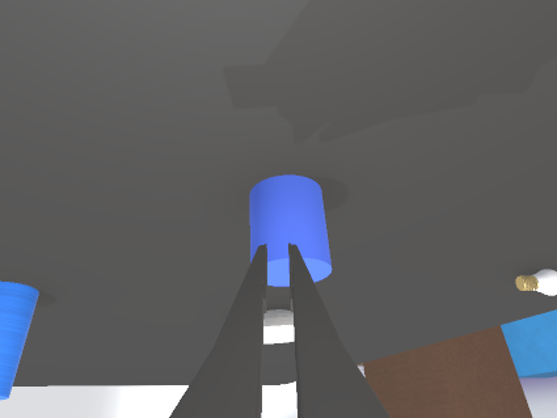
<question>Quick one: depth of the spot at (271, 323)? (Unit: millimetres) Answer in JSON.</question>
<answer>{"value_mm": 429}</answer>
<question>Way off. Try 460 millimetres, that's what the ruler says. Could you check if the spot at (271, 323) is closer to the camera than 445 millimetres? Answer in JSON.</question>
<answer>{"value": false}</answer>
